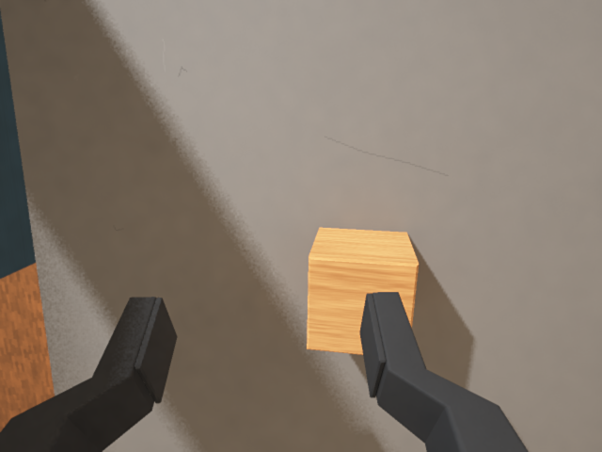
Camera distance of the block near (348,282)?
0.158 m
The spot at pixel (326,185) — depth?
0.193 m
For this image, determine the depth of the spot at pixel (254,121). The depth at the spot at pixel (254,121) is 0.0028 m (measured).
I think there's been a mix-up: it looks like 0.19 m, not 0.0028 m.
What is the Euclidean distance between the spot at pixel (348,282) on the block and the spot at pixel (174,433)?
0.183 m
